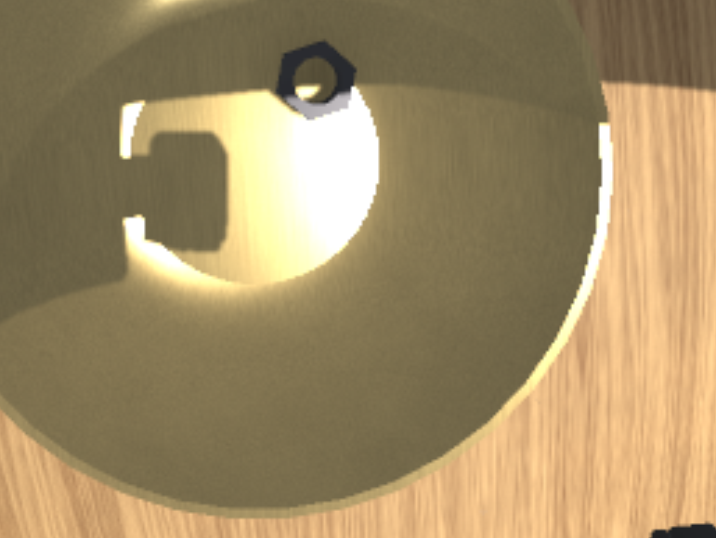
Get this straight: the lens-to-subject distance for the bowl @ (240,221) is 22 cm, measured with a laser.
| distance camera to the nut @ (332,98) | 20.8 cm |
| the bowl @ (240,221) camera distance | 22 cm |
